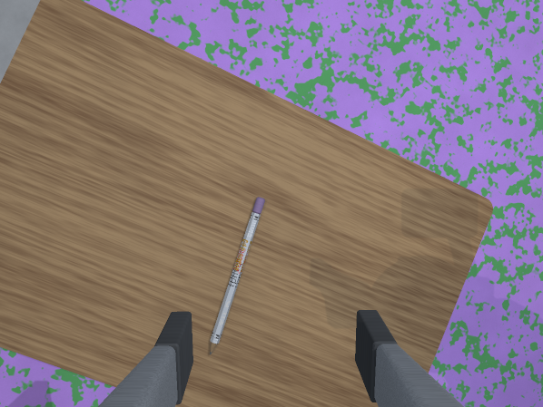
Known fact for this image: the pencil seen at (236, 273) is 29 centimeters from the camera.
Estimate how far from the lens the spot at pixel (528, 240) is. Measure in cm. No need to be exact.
Approximately 34 centimeters.

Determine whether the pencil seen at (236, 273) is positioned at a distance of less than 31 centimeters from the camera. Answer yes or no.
Yes.

